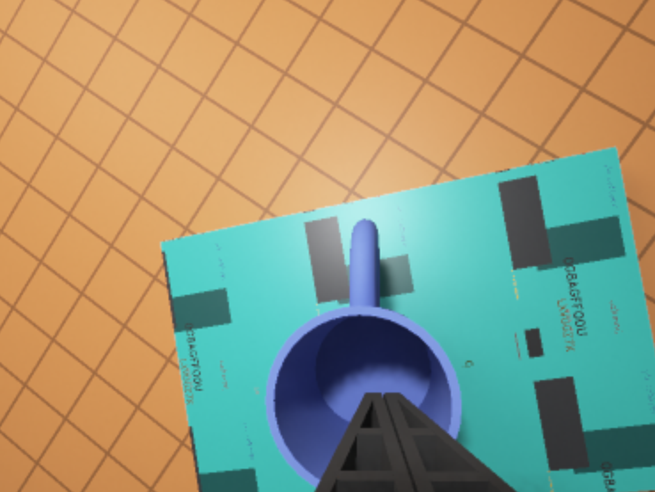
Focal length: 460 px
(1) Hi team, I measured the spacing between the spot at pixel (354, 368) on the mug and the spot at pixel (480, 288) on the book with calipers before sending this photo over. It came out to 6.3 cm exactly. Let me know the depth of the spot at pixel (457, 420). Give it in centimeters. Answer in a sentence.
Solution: It's 11.8 cm away.
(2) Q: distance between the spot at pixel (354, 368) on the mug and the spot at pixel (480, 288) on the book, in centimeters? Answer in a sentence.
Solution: It's 6.3 cm.
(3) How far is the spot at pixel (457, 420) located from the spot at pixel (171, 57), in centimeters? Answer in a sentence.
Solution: I get 22.4 cm.
